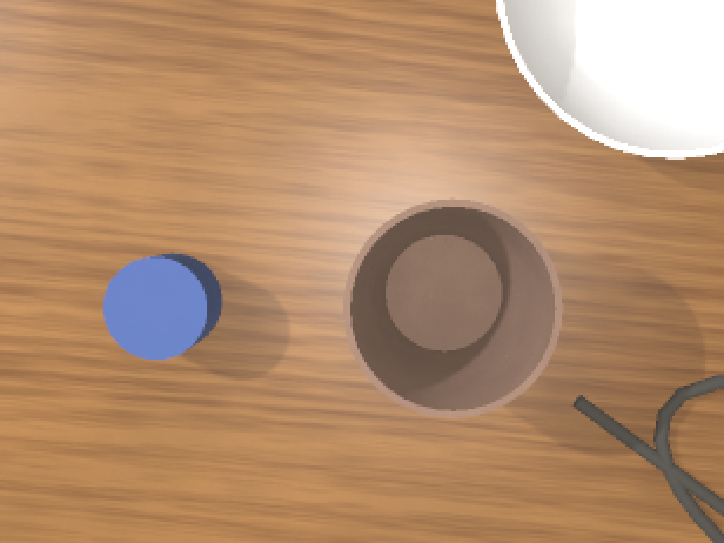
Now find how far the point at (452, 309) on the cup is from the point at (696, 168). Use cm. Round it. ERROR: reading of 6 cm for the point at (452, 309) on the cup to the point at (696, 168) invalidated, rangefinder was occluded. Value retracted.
roughly 14 cm

